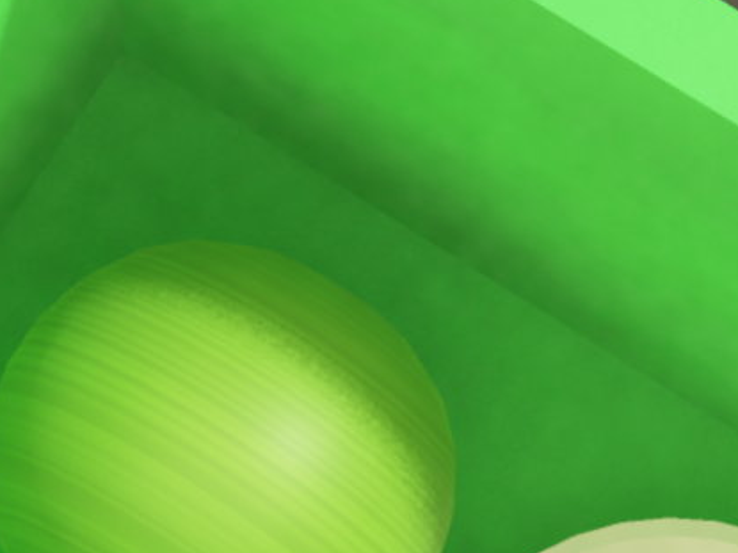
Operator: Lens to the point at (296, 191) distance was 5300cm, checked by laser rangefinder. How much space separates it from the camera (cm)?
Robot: 5300cm can't be right. It looks like about 87.7cm.
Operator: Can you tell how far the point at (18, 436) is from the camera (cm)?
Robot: about 80.5cm
